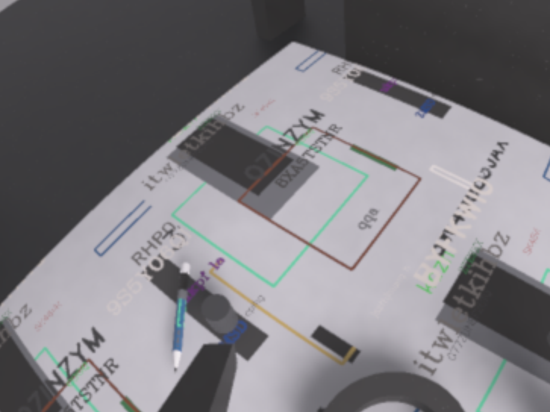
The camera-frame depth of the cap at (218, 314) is 34.5 cm.
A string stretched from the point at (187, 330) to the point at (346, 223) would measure 17.4 cm.
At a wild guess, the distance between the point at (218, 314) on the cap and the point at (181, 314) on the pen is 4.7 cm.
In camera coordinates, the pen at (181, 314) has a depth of 37.1 cm.
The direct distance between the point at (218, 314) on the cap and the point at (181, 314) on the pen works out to 4.6 cm.
